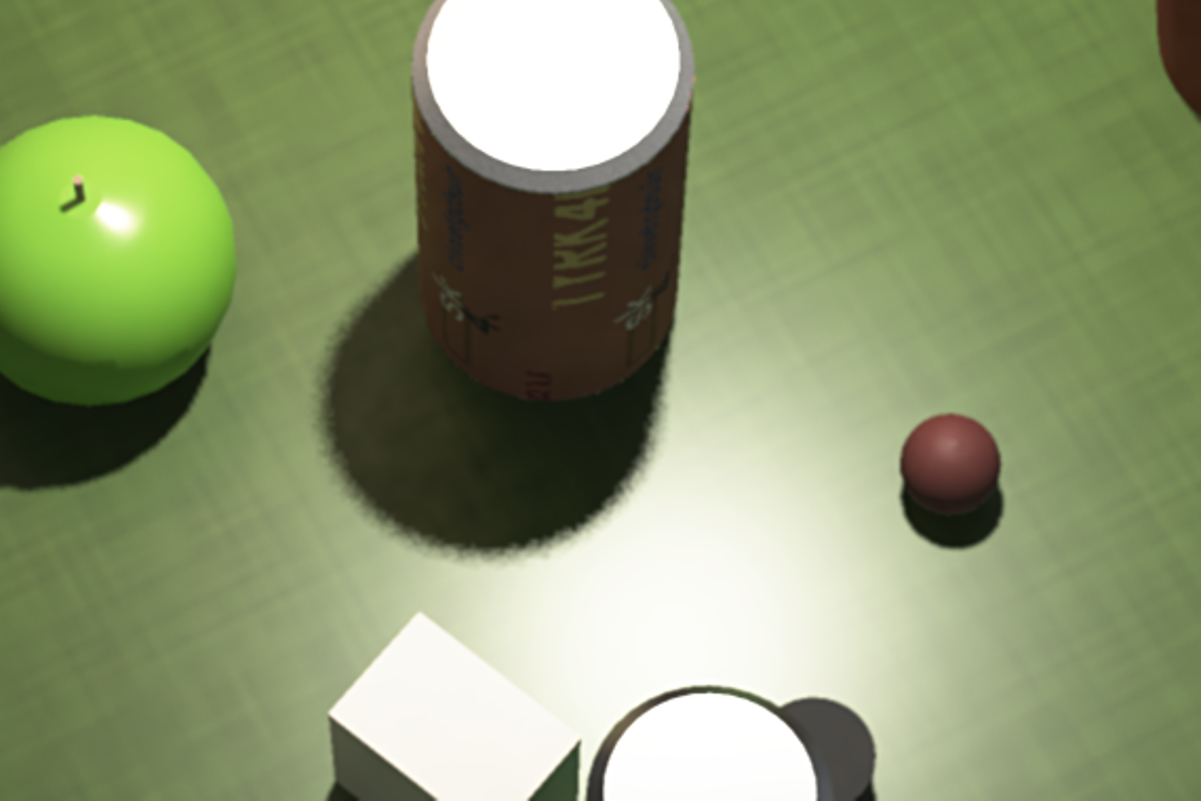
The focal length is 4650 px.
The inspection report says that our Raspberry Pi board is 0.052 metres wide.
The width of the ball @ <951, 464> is 0.024 metres.
